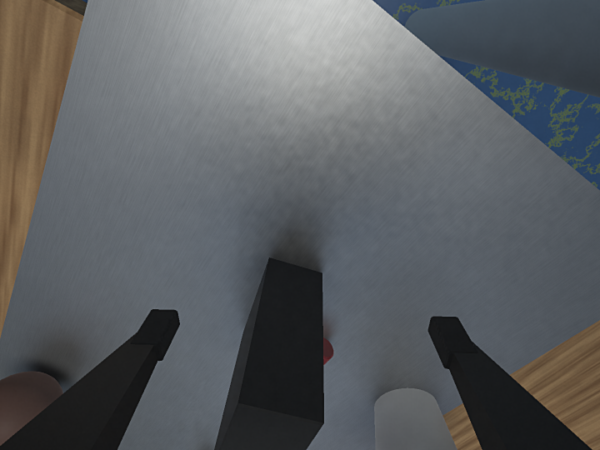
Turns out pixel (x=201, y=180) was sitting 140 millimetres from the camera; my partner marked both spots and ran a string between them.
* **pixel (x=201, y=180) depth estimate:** 140 millimetres
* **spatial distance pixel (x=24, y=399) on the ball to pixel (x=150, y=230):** 131 millimetres
